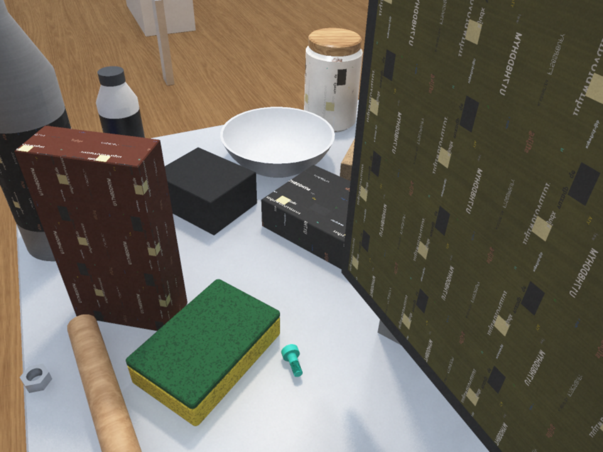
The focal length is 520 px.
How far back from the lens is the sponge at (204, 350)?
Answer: 41.9 cm
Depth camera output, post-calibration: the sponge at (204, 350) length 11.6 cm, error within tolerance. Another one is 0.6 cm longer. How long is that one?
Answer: 12.2 cm
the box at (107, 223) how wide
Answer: 10.3 cm
